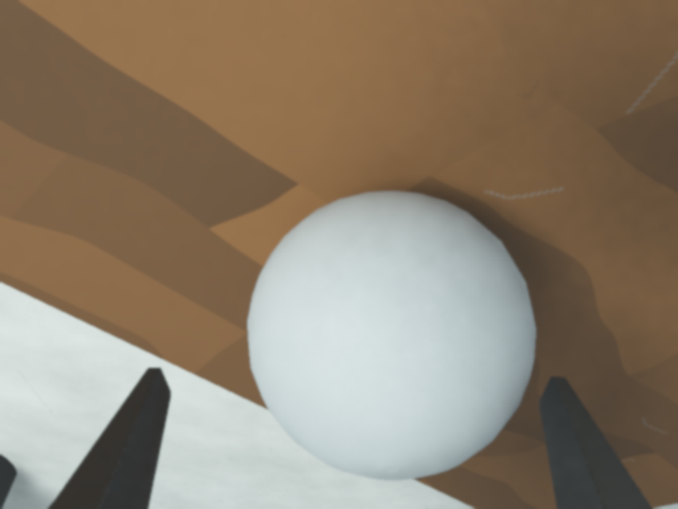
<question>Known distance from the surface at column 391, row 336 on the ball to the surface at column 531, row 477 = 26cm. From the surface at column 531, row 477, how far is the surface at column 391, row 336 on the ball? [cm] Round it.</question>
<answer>26cm.</answer>
